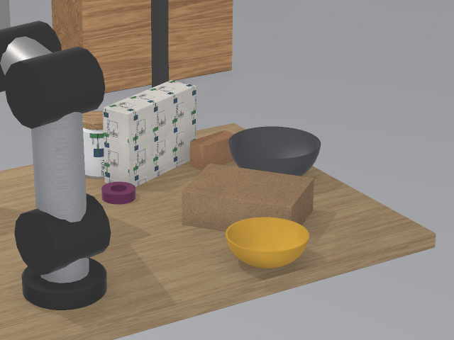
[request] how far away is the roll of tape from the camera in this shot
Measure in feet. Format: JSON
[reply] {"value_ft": 8.1}
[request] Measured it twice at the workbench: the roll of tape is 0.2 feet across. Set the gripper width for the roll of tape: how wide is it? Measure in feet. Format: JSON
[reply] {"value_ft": 0.2}
